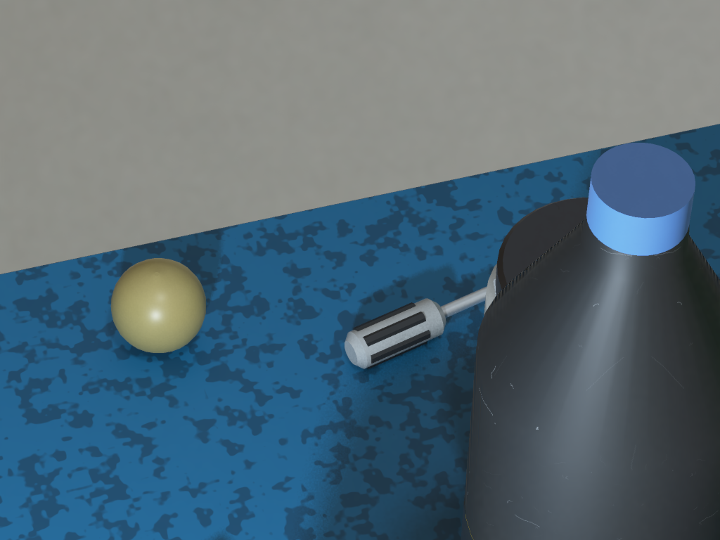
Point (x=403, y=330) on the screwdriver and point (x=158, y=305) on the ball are 4.1 inches apart.
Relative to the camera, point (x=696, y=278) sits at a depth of 31 inches.
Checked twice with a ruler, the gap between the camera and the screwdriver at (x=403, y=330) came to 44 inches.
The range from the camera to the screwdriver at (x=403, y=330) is 44 inches.
